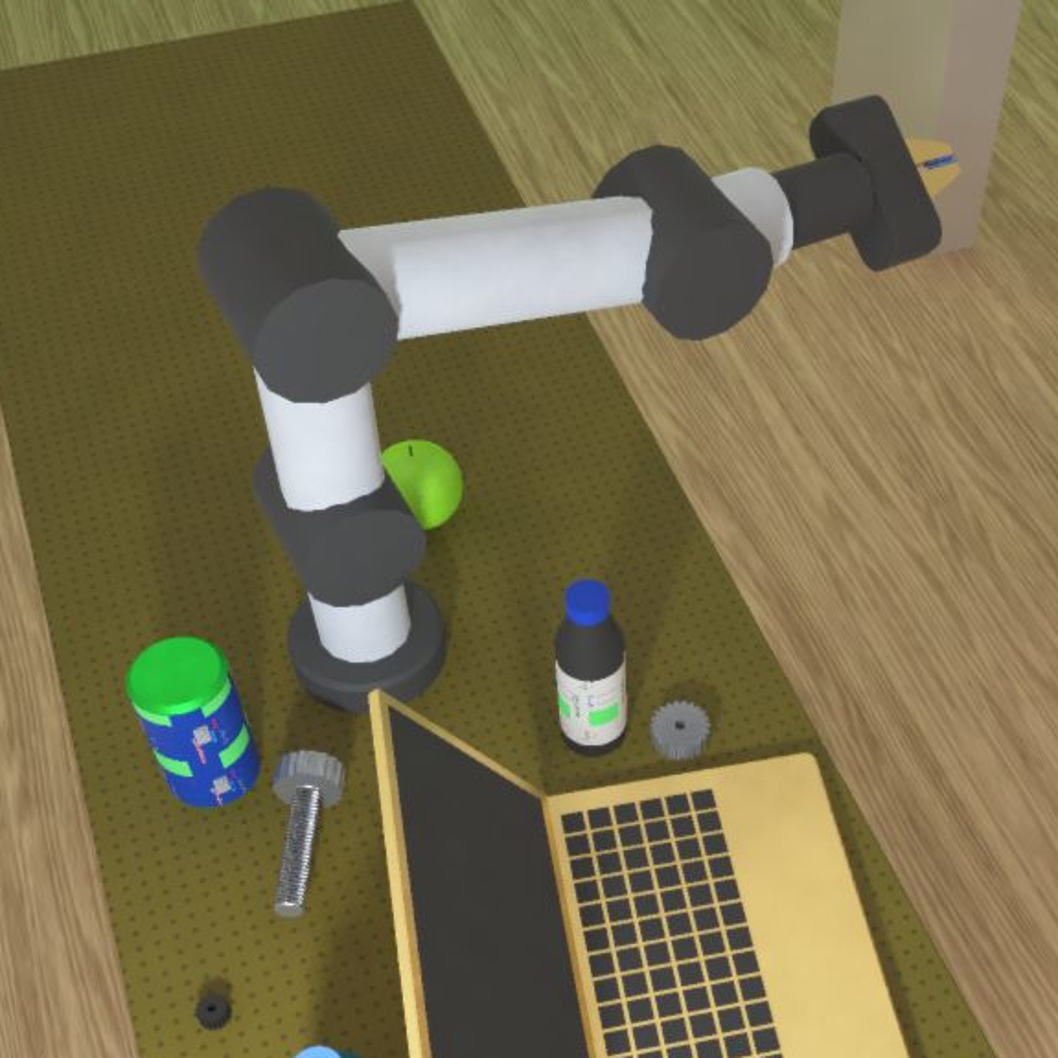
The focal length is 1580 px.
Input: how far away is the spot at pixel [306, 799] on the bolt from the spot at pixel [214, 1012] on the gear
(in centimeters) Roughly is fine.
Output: 16
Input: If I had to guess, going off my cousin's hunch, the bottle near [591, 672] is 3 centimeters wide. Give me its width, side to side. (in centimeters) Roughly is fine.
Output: 5
